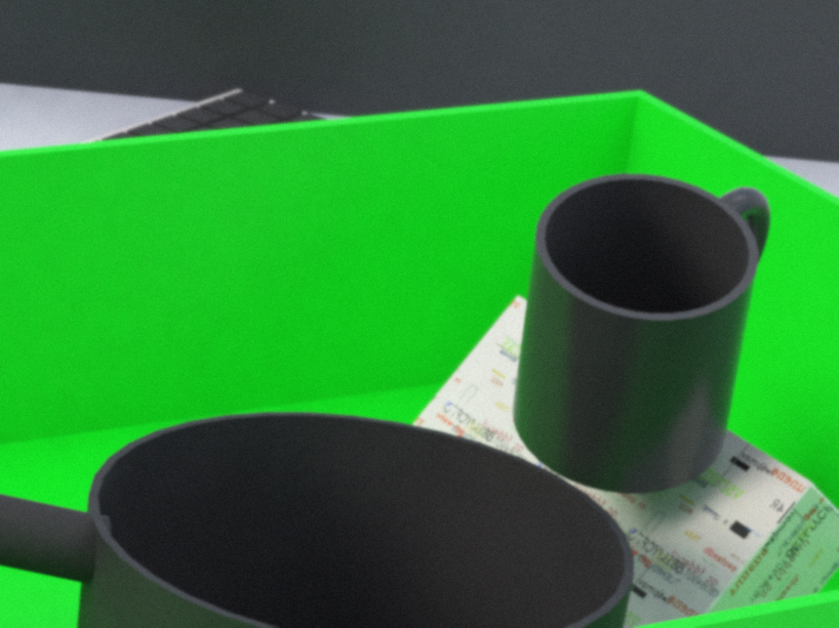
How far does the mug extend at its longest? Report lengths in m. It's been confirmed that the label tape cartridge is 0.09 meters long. 0.11 meters
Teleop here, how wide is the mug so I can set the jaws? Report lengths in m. 0.07 meters
